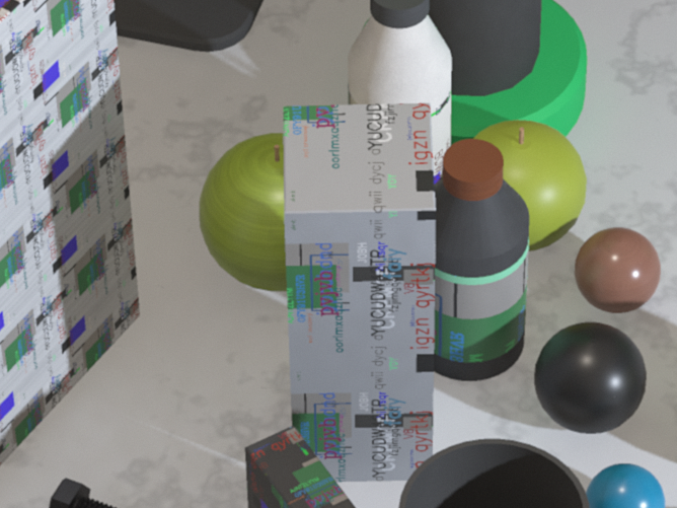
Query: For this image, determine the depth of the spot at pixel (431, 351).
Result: about 1.67 meters
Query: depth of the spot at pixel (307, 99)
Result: about 1.92 meters
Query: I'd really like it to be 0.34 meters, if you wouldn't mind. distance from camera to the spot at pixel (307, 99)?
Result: about 1.92 meters
